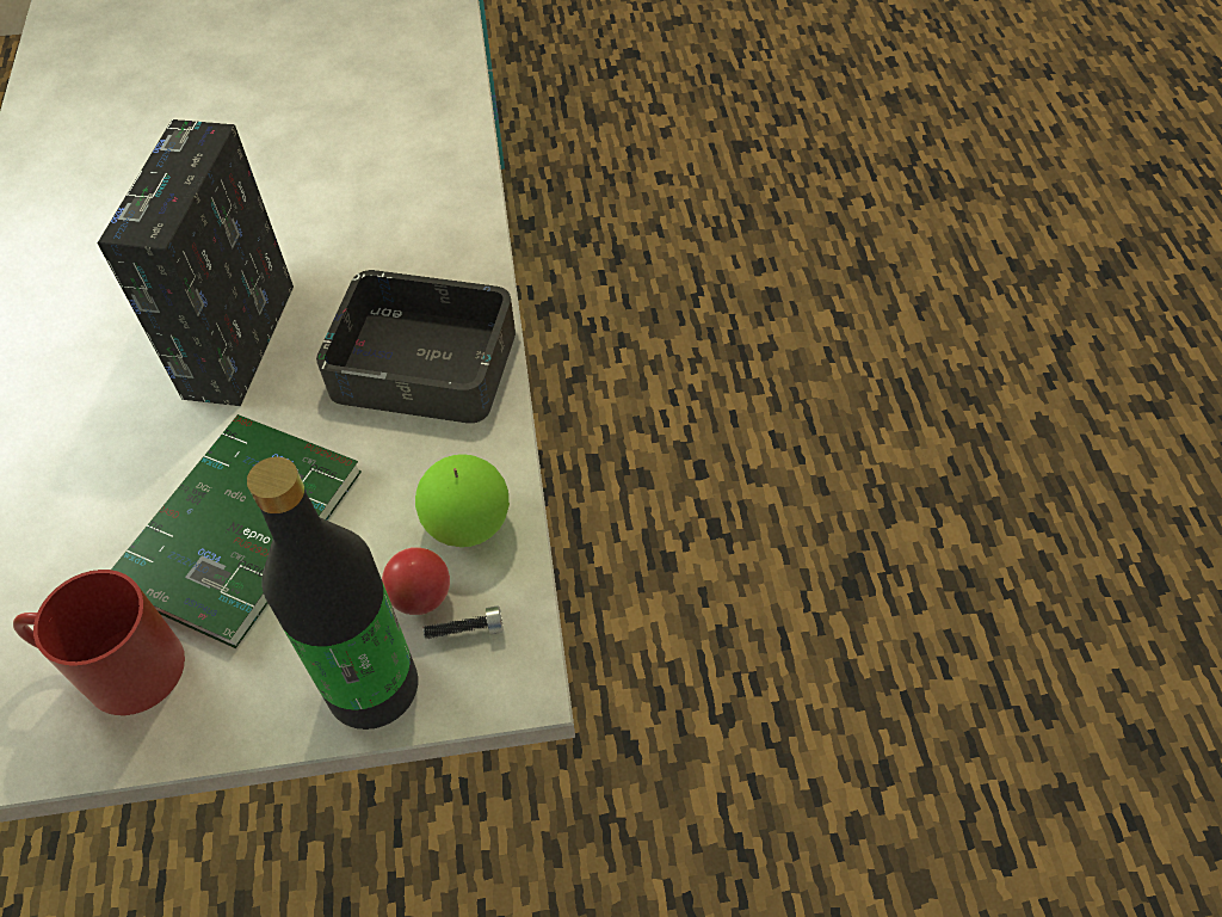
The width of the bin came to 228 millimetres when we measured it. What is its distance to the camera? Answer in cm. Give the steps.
Actual size: about 22.8 cm (from the question)
Edge pixels: (329, 332), (506, 358)
Size in pixels = sqrt((506 - 329)^2 + (358 - 332)^2) = 179 px
Focal length: about 1110 px
Depth = focal length * actual size / size in pixels = 1110 * 22.8 / 179 = 141.4 cm
